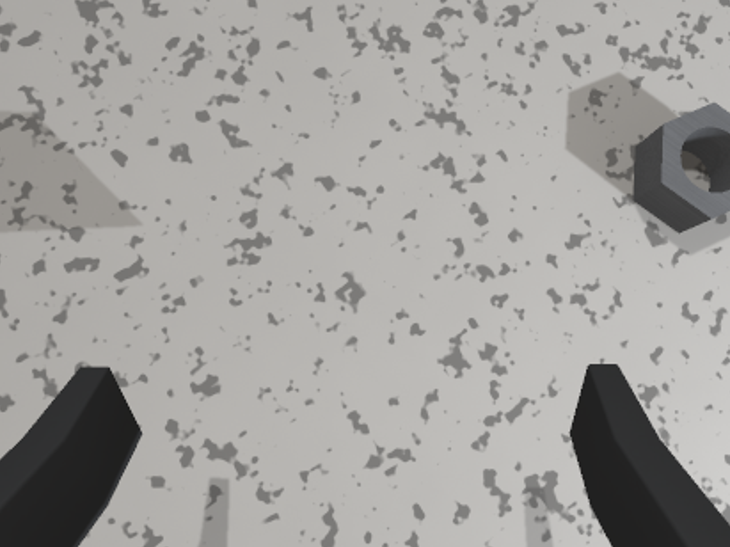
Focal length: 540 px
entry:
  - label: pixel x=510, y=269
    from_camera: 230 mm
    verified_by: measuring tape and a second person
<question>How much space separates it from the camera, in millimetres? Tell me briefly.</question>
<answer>The camera is 230 mm from pixel x=510, y=269.</answer>
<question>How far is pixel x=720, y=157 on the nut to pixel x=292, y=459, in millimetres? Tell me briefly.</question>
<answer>Straight line: 222 mm.</answer>
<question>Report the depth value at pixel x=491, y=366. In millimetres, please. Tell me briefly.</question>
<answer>The camera is 222 mm from pixel x=491, y=366.</answer>
